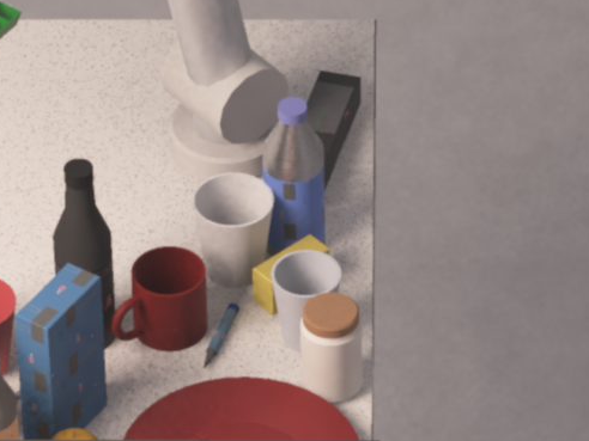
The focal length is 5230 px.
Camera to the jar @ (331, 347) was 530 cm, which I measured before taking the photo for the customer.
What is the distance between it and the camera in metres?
5.3 metres.
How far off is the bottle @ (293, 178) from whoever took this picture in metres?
5.44 metres.
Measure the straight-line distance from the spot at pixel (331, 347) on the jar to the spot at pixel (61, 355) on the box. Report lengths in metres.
0.28 metres.
